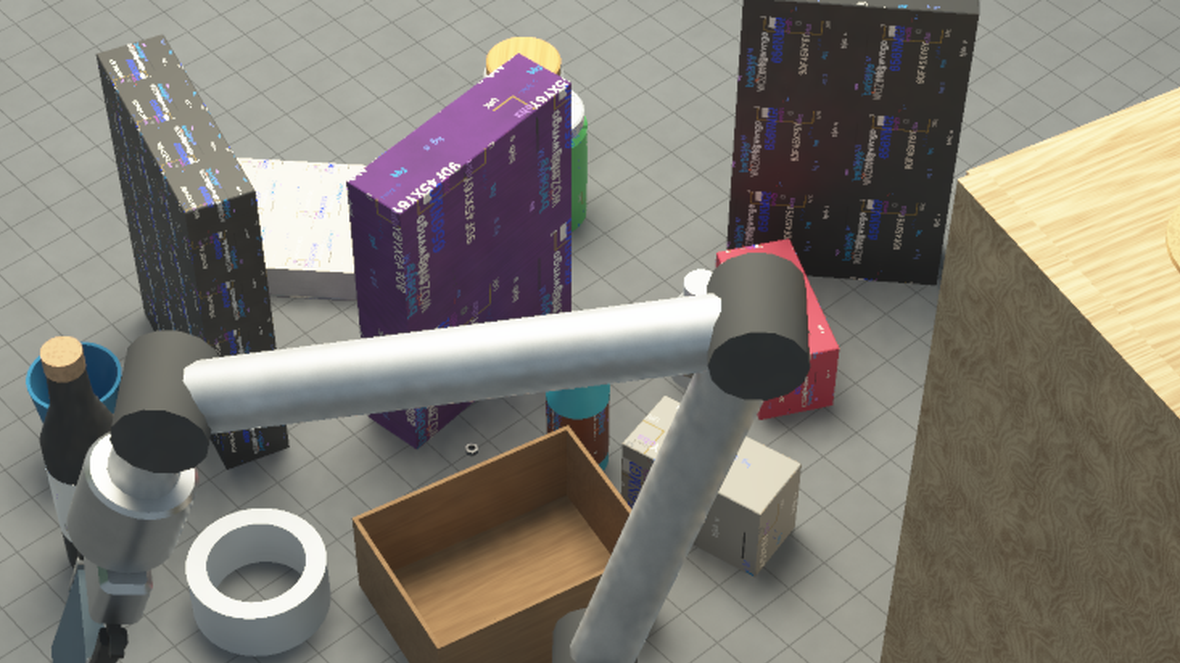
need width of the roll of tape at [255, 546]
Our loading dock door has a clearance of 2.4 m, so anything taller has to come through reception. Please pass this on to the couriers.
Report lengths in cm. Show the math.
Distance: about 186.2 cm
Edges: (191, 593), (327, 570)
Span in the image = sqrt((327 - 191)^2 + (593 - 570)^2) = 138 px
Focal length: about 2460 px
True span = distance * span in the image / focal length = 186.2 * 138 / 2460 = 10.4 cm
